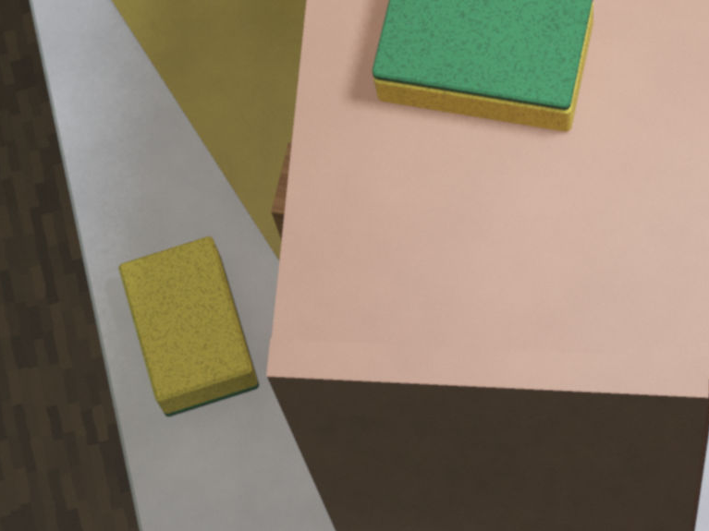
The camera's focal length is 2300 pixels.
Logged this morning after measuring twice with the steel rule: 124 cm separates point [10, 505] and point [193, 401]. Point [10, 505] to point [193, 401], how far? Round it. 124 cm
